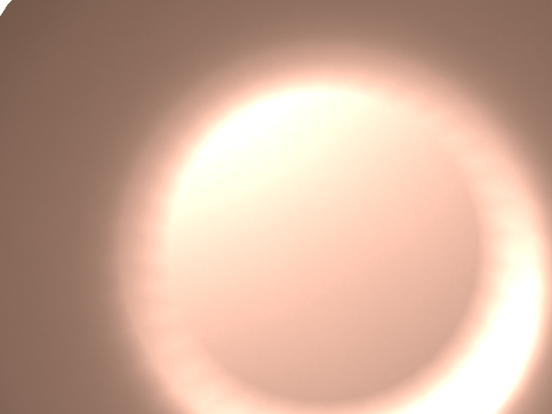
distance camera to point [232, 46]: 31.5 centimetres.
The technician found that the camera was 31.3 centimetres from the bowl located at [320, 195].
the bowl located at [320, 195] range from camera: 31.3 centimetres.
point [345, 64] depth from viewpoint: 31.5 centimetres.
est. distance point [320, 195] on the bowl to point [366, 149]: 1.1 centimetres.
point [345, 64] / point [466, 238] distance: 3.5 centimetres.
